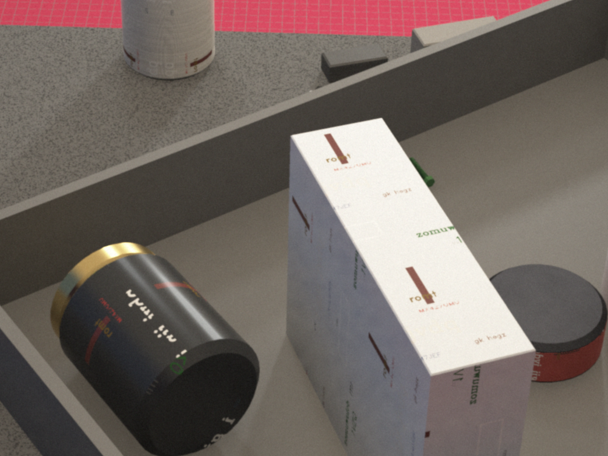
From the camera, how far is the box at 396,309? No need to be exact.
87cm
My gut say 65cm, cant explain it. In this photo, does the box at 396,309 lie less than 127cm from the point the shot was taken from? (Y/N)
Y
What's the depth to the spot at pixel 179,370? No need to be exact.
96cm
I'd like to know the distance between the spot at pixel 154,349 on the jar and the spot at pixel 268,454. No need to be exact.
11cm
